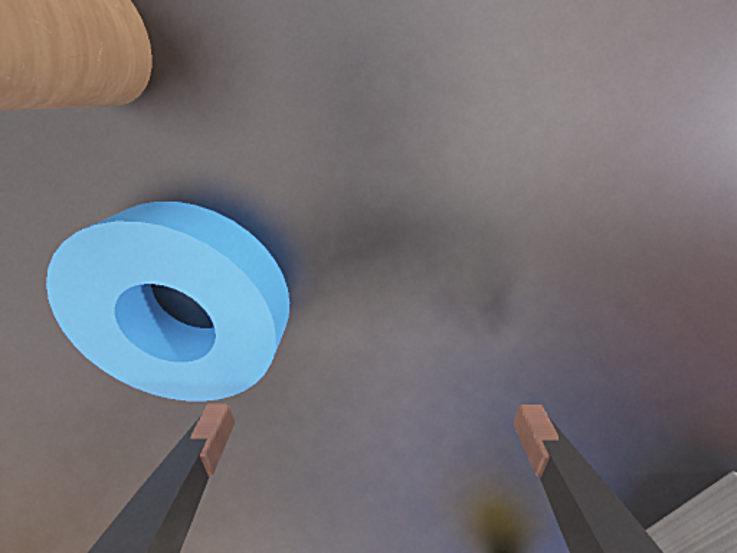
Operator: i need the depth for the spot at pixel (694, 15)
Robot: 3.1 inches.
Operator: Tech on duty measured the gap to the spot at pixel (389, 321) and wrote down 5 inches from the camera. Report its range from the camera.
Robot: 5 inches.
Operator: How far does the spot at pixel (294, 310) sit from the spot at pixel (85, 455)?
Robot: 6.3 inches.
